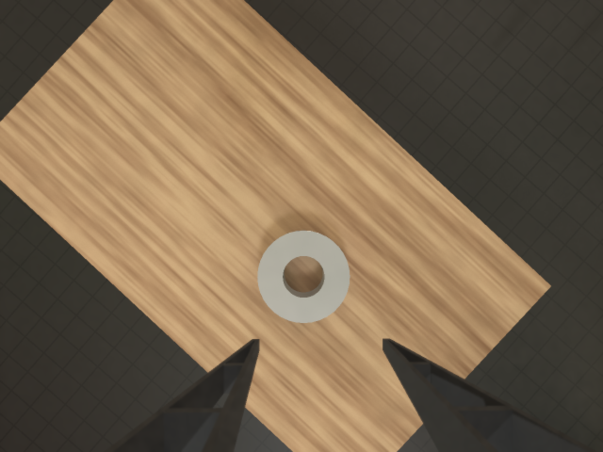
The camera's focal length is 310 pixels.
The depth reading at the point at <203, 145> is 254 millimetres.
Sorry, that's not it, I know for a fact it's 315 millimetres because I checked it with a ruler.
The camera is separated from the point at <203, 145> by 315 millimetres.
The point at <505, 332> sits 315 millimetres from the camera.
